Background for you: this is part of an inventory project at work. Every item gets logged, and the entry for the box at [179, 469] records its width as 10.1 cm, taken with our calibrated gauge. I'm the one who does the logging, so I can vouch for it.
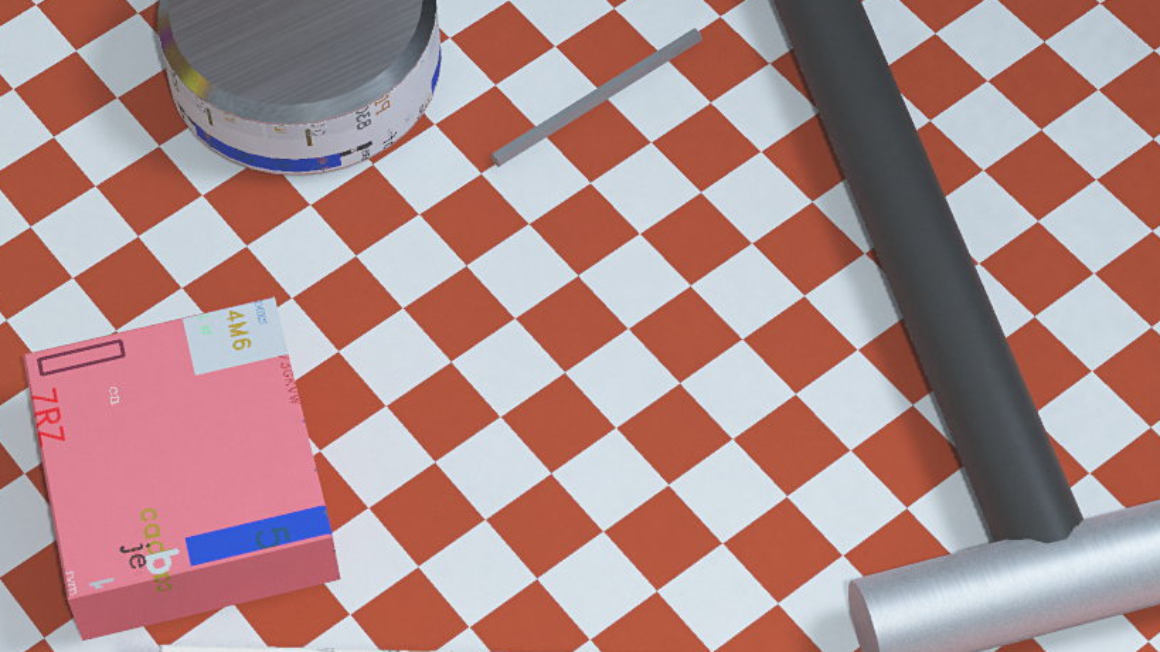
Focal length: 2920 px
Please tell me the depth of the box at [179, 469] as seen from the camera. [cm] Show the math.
True size = 10.1 cm (given)
Opposite edges: (49, 498), (307, 437)
Apparent size = sqrt((307 - 49)^2 + (498 - 437)^2) = 265 px
Distance from the camera = focal length * true size / apparent size = 2920 * 10.1 / 265 = 111.3 cm
